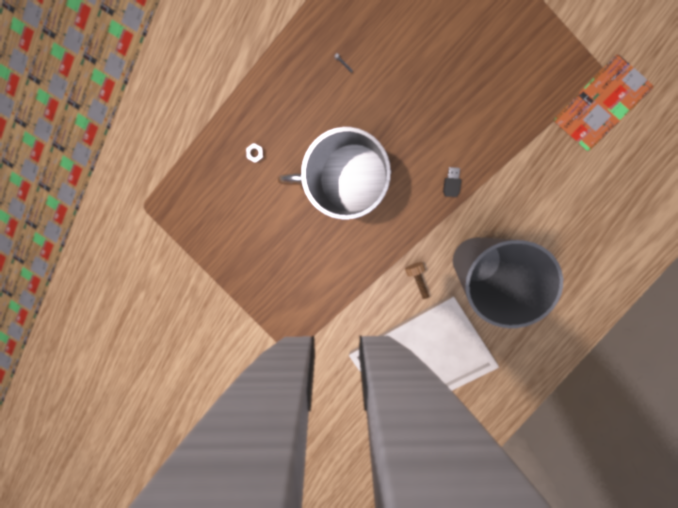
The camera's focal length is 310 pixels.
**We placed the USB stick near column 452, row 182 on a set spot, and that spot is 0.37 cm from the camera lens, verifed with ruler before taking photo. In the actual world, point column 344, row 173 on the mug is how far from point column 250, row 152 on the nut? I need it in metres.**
approx. 0.122 m

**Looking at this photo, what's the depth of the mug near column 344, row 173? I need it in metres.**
approx. 0.391 m

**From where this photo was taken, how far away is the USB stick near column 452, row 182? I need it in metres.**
Roughly 0.37 m. The 0.37 cm figure must have the wrong number or unit.

